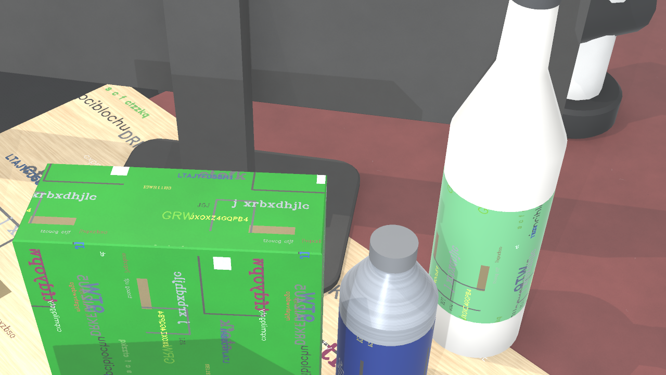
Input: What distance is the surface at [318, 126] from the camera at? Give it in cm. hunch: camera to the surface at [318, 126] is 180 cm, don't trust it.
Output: 87.6 cm or so.
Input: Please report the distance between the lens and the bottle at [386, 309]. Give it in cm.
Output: 53.6 cm or so.
